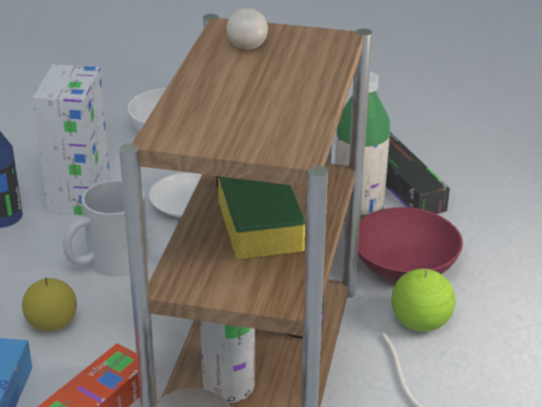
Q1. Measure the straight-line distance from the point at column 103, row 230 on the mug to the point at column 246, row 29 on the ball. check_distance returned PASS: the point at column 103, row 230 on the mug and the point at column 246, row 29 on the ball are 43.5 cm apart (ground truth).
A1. 43.5 cm

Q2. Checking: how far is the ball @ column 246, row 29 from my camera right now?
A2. ~126.6 cm

